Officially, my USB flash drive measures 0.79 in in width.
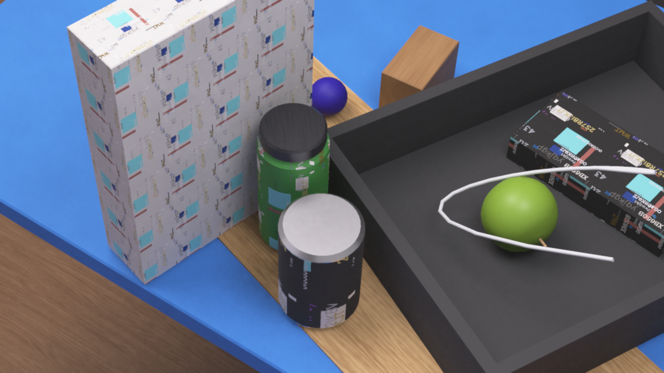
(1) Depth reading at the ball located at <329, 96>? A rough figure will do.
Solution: 49 in.
